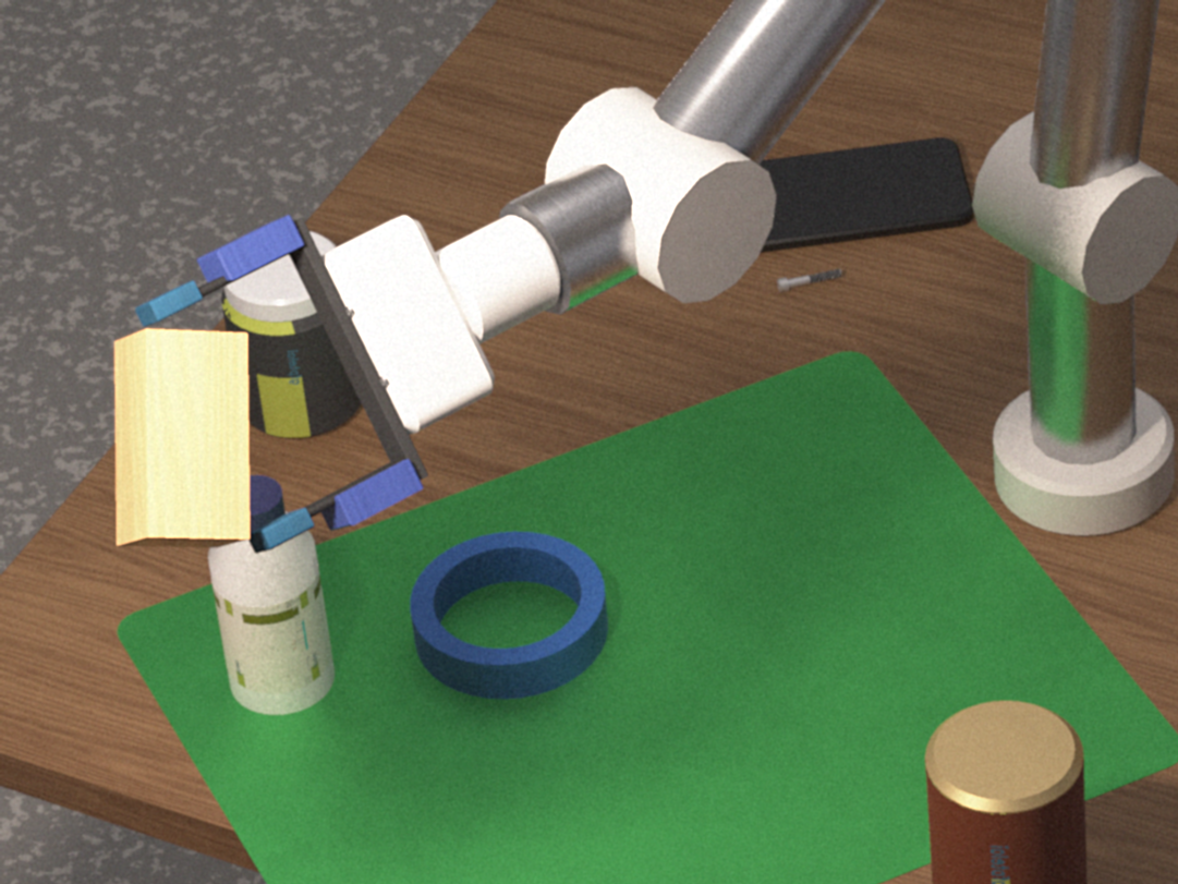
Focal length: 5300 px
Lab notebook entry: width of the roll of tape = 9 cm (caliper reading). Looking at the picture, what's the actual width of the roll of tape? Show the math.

Physical size ≈ 9.0 cm (given)
So the width is 9.0 cm.
